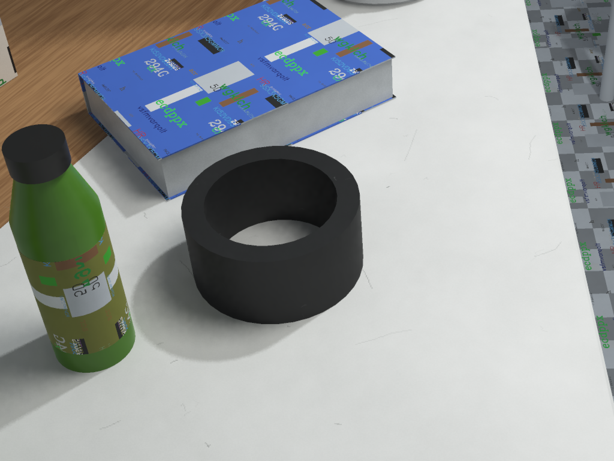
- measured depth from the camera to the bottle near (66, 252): 51.5 cm.
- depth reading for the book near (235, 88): 70.6 cm.
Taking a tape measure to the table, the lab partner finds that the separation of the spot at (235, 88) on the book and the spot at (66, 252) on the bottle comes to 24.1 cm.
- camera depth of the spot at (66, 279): 55.3 cm.
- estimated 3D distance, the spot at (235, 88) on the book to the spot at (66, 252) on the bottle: 24.1 cm.
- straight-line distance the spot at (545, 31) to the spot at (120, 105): 189.4 cm.
